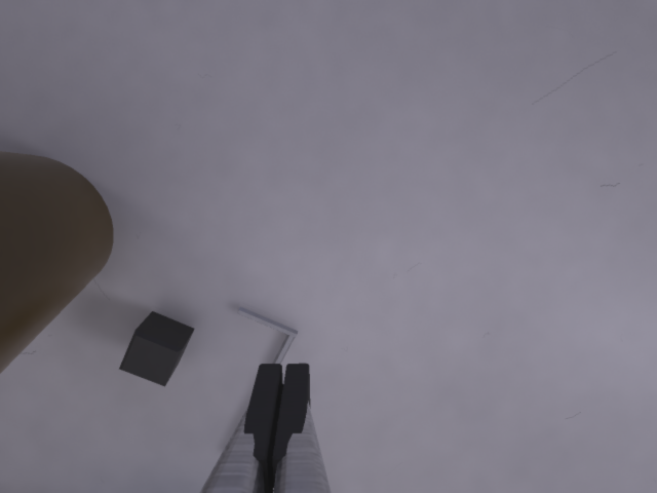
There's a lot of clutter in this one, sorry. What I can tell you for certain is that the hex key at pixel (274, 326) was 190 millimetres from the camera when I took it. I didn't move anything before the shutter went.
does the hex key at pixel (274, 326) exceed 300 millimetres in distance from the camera no
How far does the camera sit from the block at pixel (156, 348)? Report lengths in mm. roughly 170 millimetres
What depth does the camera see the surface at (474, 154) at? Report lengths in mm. roughly 175 millimetres
